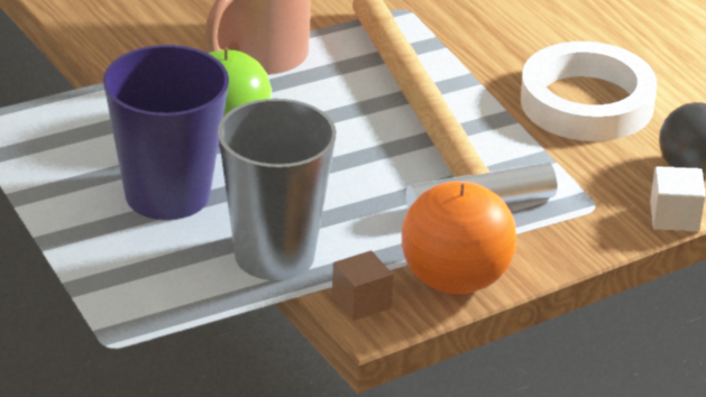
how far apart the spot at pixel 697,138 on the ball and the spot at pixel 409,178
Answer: Around 0.22 m, point to point.
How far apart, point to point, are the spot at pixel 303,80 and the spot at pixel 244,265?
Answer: Around 0.25 m.
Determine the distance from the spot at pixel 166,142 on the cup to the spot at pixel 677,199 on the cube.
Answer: Estimated: 0.38 m.
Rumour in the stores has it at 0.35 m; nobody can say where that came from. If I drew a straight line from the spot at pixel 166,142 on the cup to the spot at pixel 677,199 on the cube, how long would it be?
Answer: 0.38 m
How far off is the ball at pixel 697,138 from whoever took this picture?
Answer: The camera is 1.84 m from the ball at pixel 697,138.
